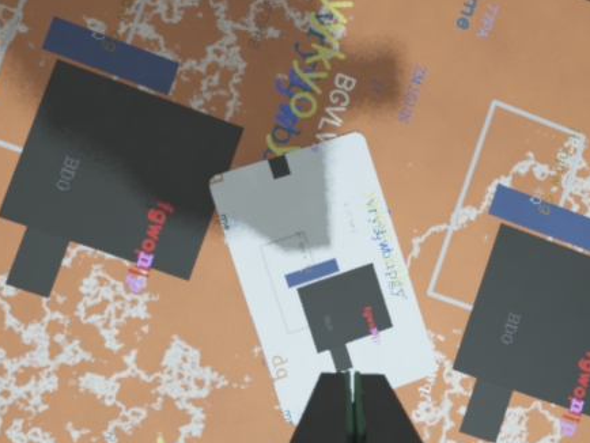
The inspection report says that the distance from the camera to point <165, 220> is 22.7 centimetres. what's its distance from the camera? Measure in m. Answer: 0.227
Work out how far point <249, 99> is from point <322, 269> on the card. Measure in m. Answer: 0.082
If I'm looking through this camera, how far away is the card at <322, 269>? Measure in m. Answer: 0.231
